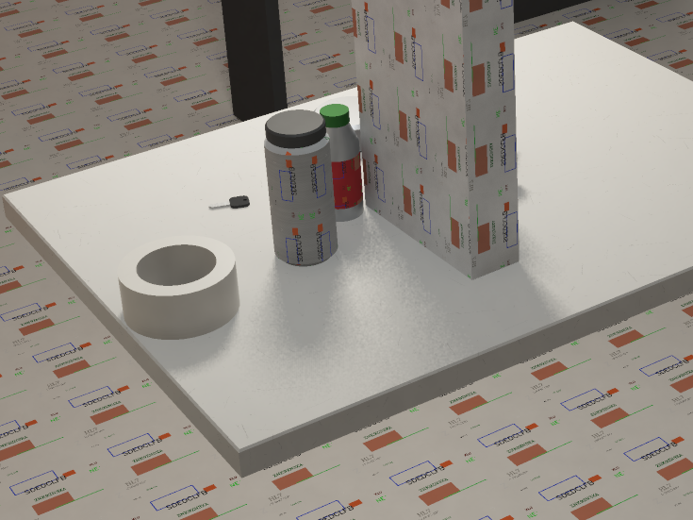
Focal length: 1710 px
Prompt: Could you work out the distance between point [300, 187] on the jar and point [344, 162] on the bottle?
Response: 0.11 meters

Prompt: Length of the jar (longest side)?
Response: 0.16 meters

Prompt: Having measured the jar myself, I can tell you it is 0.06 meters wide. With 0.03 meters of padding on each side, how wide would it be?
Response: 0.12 meters

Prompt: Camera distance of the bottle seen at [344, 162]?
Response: 1.7 meters

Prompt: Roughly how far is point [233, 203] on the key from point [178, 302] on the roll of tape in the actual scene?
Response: 0.25 meters

